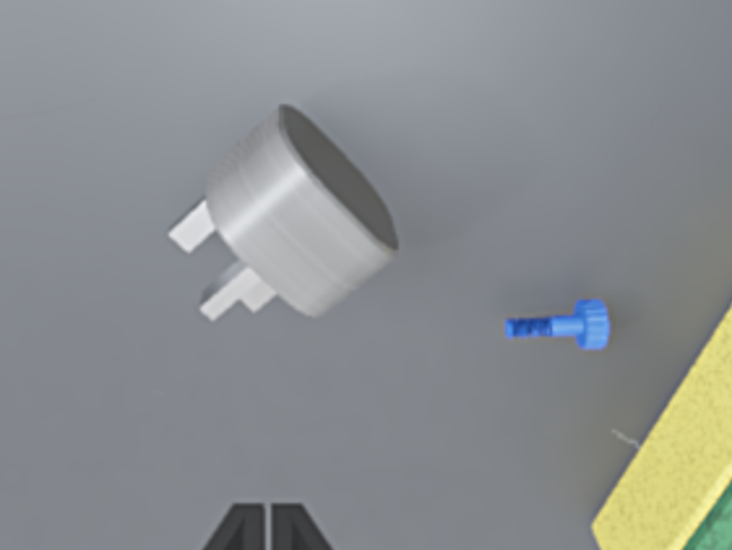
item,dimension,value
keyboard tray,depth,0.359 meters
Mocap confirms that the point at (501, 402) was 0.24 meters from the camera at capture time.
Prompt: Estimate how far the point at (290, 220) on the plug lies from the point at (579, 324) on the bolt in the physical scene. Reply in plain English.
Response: The vector from the point at (579, 324) on the bolt to the point at (290, 220) on the plug has a length of 0.087 meters.

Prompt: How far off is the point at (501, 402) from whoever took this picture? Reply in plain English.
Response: The point at (501, 402) is at a depth of 0.24 meters.

